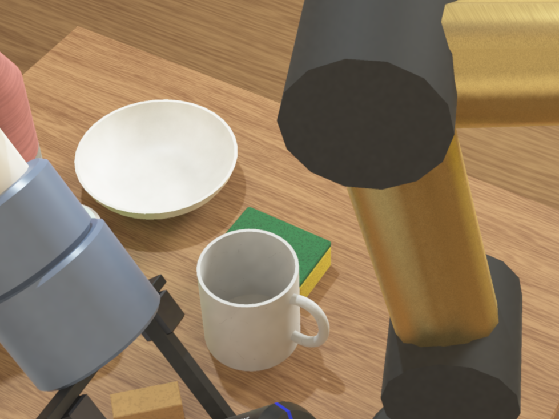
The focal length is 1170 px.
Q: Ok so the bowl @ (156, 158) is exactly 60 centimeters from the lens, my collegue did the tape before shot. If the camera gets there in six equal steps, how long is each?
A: 10 centimeters.
